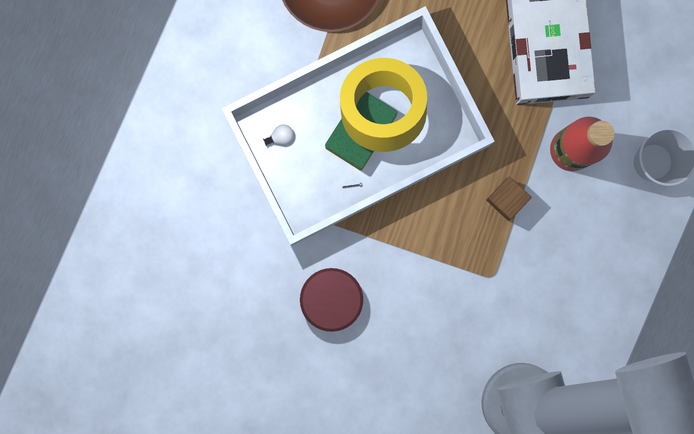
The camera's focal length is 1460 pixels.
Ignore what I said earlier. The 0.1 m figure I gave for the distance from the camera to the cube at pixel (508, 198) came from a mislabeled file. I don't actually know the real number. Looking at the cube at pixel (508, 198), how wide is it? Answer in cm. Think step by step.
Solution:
Depth ≈ 194.1 cm
Endpoints: (497, 187), (520, 209)
Span in pixels = √((520 − 497)² + (209 − 187)²) = 32 px
Physical span = depth × span in pixels / focal length = 194.1 × 32 / 1460 = 4.3 cm
